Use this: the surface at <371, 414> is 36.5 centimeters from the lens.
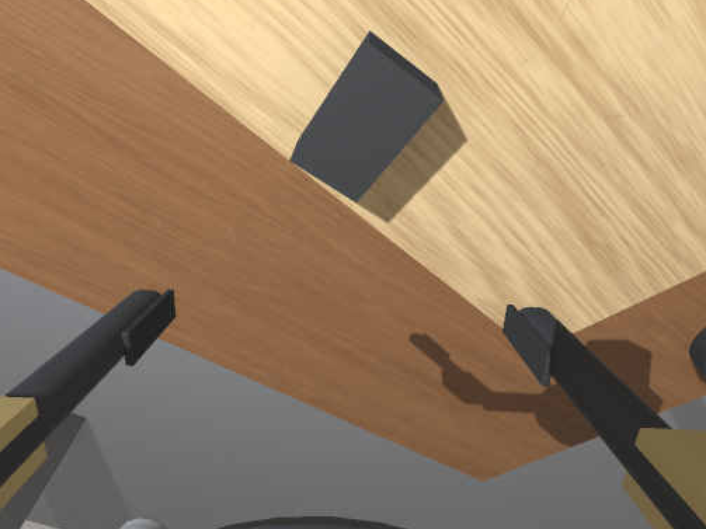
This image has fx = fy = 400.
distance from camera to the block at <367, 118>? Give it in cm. roughly 16.4 centimeters
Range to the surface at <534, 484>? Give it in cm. roughly 180.3 centimeters
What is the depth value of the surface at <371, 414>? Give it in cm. 36.5 centimeters
